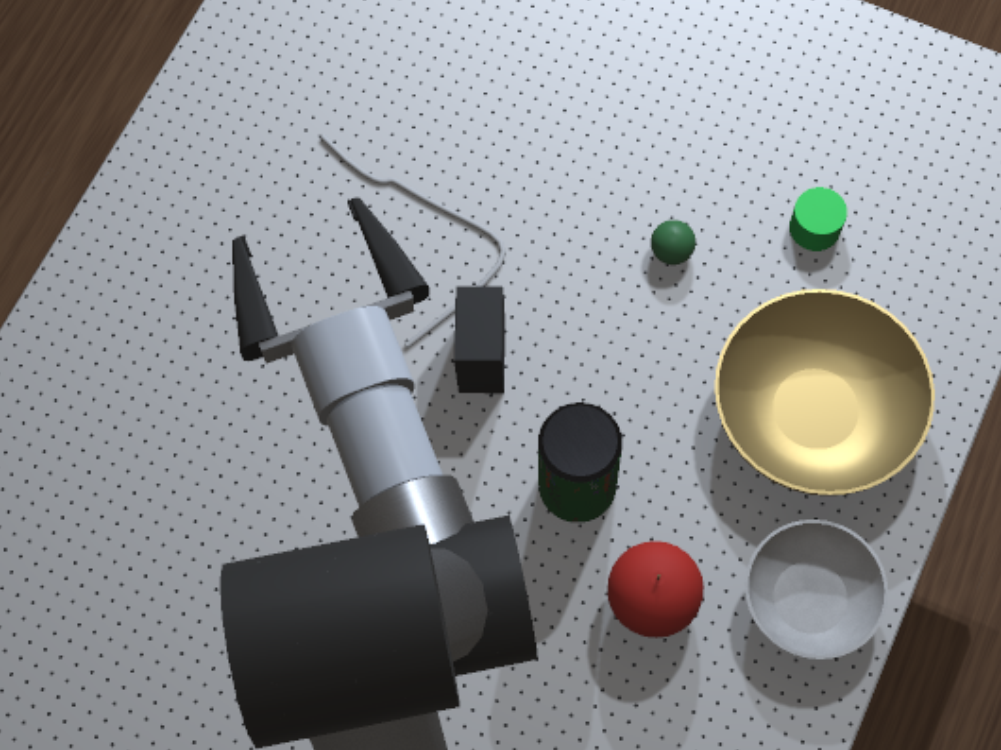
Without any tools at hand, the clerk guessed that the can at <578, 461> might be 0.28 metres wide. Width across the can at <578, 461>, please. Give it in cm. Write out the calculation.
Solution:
Distance from the camera ≈ 126.3 cm
Edge pixels: (539, 462), (618, 462)
Apparent span = 618 − 539 = 79 px
Focal length ≈ 1630 px
True span = distance from the camera × apparent span ÷ focal length = 126.3 × 79 ÷ 1630 = 6.1 cm
